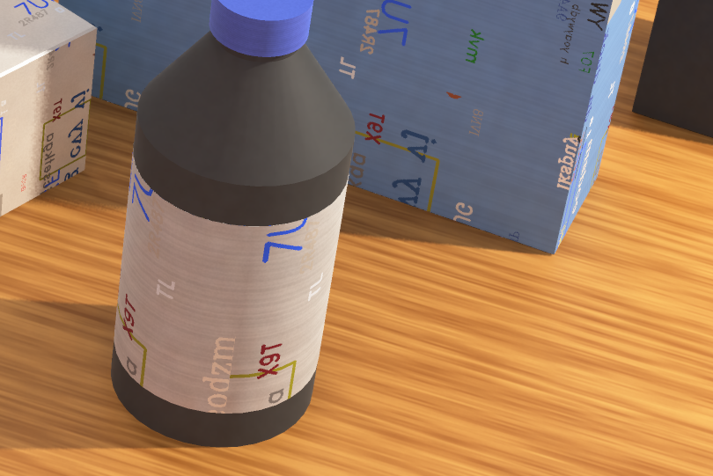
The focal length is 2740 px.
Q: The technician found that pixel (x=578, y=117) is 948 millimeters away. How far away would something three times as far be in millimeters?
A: 2844 millimeters.
